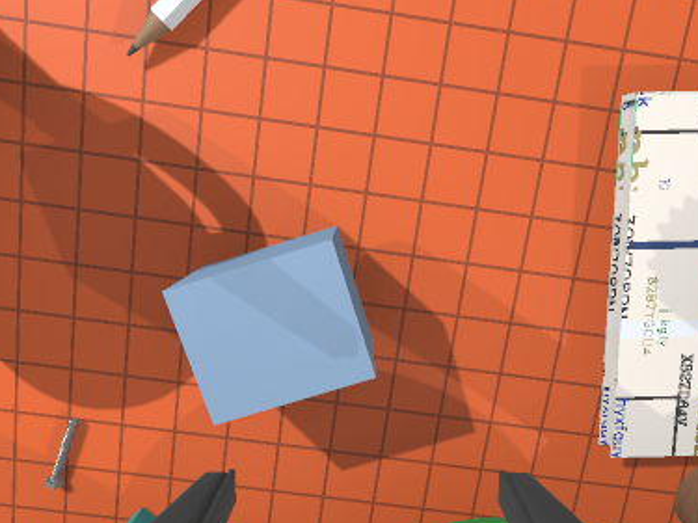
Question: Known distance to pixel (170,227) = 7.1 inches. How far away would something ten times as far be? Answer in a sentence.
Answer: That would be 71 inches.

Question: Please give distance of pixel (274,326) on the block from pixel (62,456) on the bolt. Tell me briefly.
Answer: Straight line: 4 inches.

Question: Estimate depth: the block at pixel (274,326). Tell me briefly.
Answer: 5.8 inches from the camera.

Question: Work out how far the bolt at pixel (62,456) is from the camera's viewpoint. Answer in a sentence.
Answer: The camera is 7.5 inches from the bolt at pixel (62,456).

